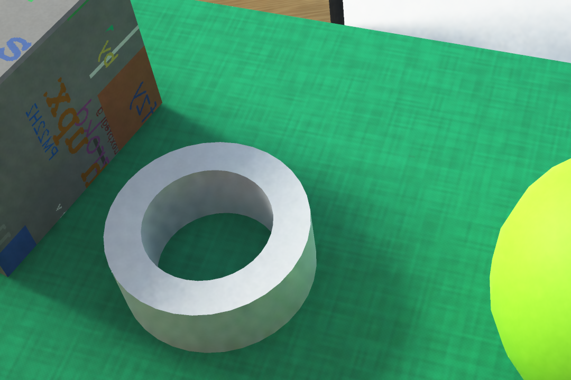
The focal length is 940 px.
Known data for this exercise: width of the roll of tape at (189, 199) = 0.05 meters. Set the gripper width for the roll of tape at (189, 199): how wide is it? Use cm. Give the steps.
Actual span = 5.0 cm (your figure)
Answer: 5.0 cm
